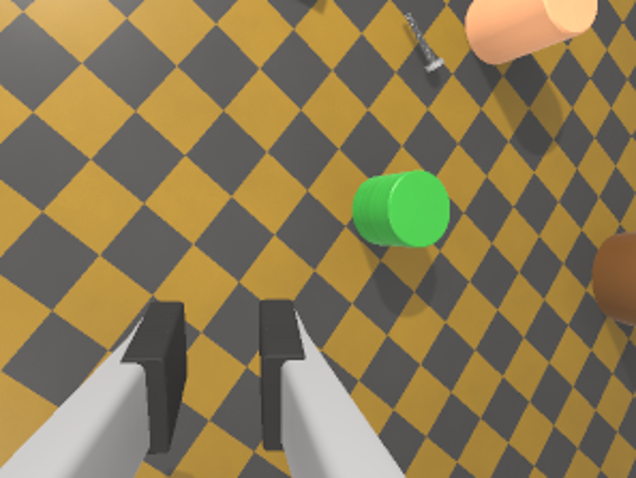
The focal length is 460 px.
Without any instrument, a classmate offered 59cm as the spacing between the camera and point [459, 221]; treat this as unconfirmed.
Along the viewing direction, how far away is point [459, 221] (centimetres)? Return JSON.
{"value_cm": 27.8}
